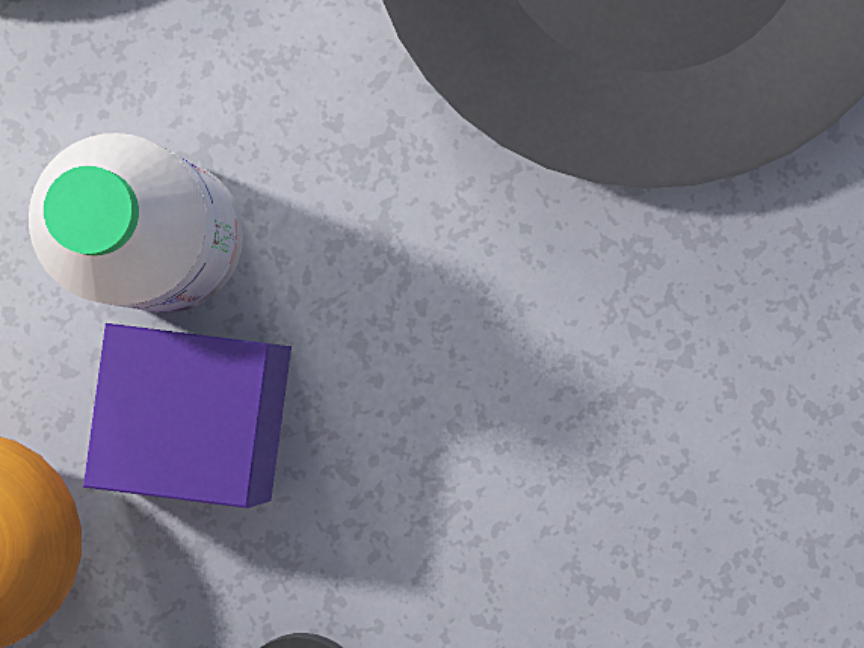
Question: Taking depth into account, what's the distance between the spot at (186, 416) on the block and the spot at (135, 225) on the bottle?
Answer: Straight line: 9.7 cm.

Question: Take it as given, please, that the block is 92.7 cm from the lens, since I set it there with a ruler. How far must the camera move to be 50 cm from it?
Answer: It works out to 42.7 cm.

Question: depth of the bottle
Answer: That's 85.9 cm.

